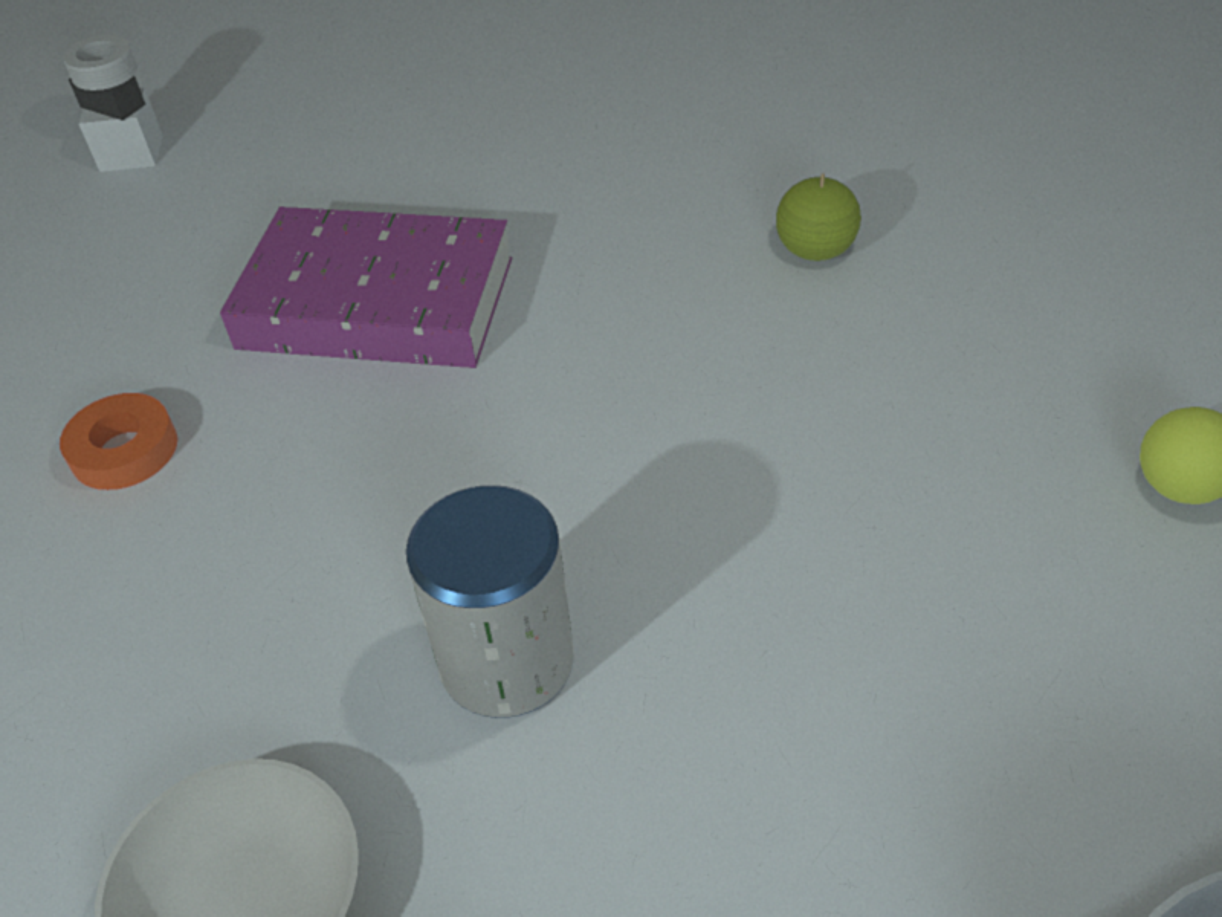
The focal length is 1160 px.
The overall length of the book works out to 18.2 cm.
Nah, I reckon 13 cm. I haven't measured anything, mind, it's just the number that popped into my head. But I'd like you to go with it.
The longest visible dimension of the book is 18.2 cm.
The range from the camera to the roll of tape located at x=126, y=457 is 72.9 cm.
